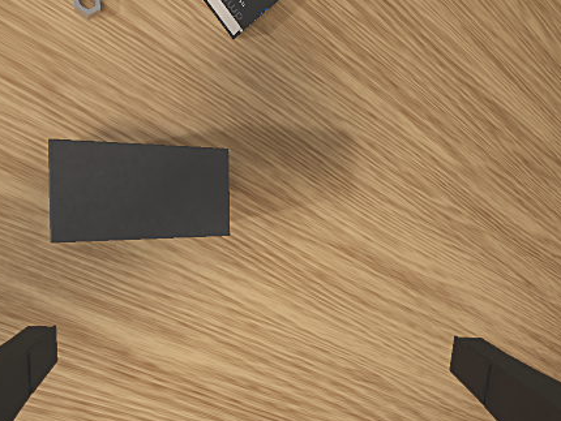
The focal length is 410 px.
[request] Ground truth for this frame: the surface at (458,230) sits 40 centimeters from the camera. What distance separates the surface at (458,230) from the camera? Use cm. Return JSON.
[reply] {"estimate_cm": 40}
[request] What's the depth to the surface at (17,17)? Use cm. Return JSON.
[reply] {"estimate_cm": 21.6}
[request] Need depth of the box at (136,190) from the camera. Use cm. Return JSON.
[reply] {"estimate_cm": 17.9}
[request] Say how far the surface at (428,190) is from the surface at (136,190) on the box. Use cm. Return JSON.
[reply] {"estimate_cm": 28}
